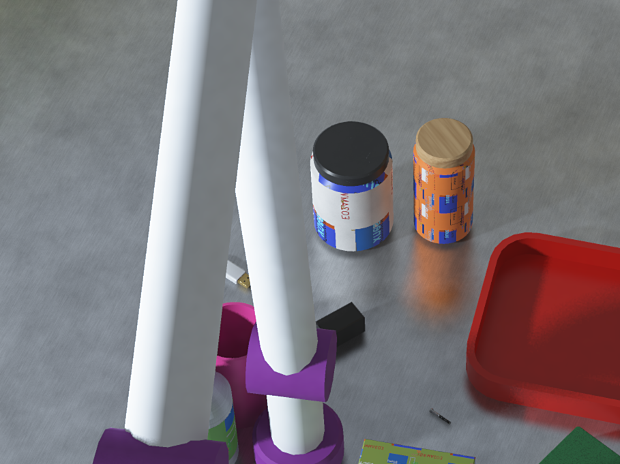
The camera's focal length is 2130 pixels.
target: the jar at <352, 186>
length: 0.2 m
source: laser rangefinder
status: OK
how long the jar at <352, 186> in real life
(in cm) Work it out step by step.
Real span = 20.0 cm (from the question)
Answer: 20.0 cm
